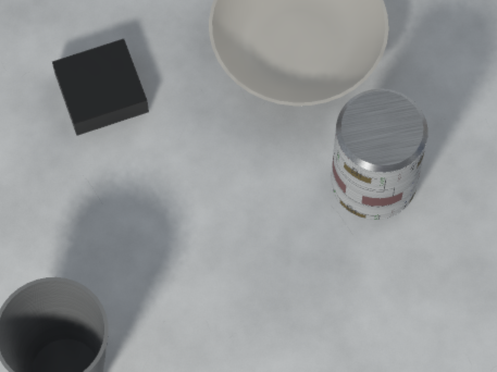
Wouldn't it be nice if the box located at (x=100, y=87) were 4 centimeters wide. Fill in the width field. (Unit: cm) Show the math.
Depth ≈ 146.4 cm
Endpoints: (64, 98), (137, 74)
Apparent span = √((137 − 64)² + (98 − 74)²) = 77 px
Focal length ≈ 1690 px
Actual span = depth × apparent span ÷ focal length = 146.4 × 77 ÷ 1690 = 6.7 cm
